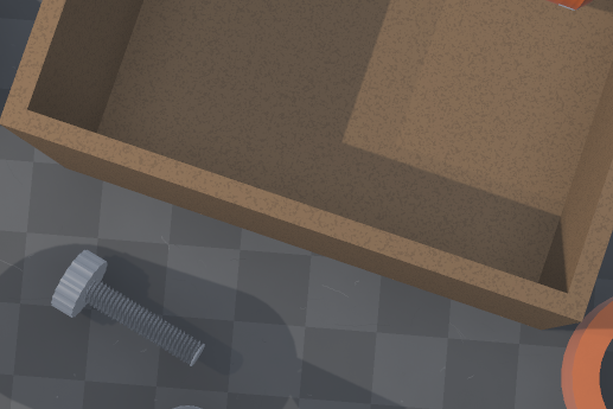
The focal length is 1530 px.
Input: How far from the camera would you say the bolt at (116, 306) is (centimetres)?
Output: 88.6
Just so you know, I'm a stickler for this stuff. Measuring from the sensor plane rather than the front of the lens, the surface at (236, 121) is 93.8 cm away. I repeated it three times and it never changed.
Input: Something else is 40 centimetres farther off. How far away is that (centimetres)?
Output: 133.8
